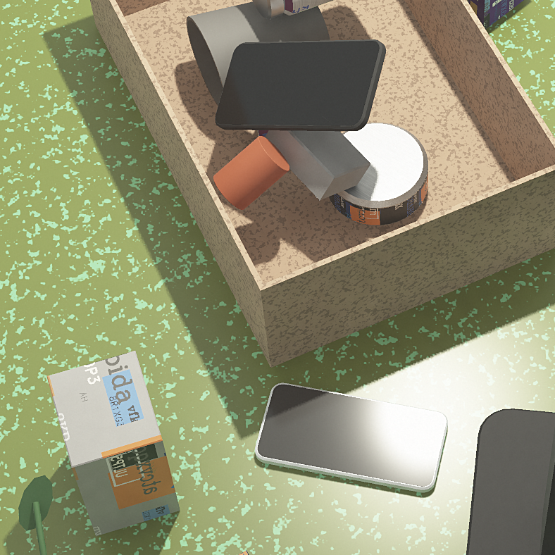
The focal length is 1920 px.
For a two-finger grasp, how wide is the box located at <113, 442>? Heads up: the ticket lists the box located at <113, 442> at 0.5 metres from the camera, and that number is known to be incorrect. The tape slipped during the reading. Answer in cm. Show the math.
Depth ~ 134.3 cm
Edge pixels: (69, 456), (159, 429)
Size in the image = sqrt((159 - 69)**2 + (456 - 429)**2) = 94 px
Physical size = depth * size in the image / focal length = 134.3 * 94 / 1920 = 6.6 cm
